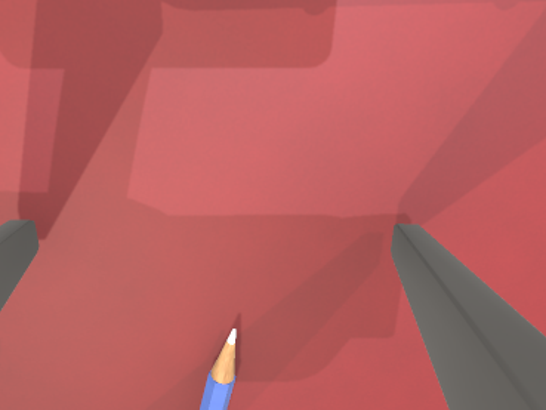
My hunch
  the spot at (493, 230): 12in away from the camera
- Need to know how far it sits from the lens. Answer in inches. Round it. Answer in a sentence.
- The spot at (493, 230) sits about 5in away.
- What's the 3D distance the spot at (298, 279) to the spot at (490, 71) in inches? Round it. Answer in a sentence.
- My estimate is 3in.
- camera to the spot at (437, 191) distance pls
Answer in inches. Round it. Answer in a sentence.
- It's about 5in away.
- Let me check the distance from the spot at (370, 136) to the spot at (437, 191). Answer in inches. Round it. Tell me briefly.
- About 1in, straight-line.
